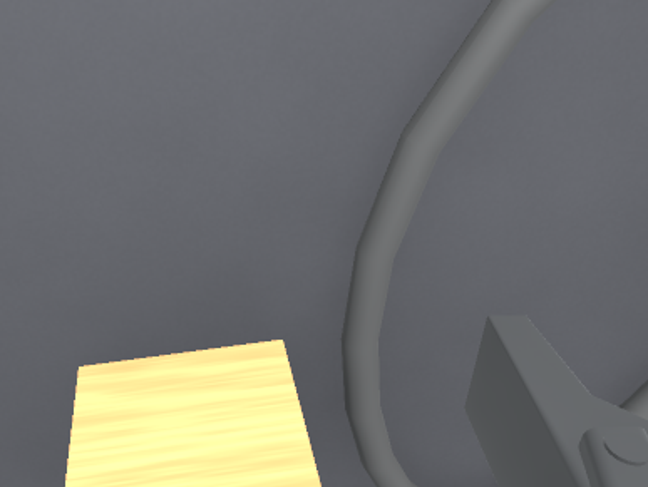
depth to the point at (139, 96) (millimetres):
108
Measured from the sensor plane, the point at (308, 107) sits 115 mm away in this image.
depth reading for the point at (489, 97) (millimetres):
121
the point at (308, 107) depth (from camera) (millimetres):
115
